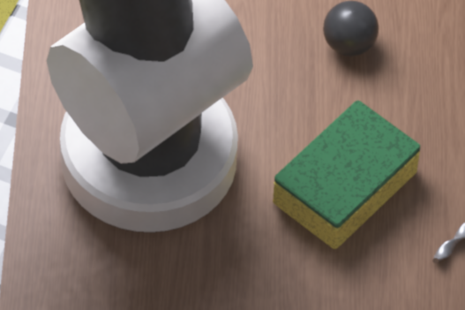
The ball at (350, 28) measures 0.04m across.
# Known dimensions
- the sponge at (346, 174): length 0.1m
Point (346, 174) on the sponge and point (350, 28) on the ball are 0.13m apart.
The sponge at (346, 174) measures 0.07m across.
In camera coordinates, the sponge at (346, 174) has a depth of 2.08m.
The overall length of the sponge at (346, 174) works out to 0.1m.
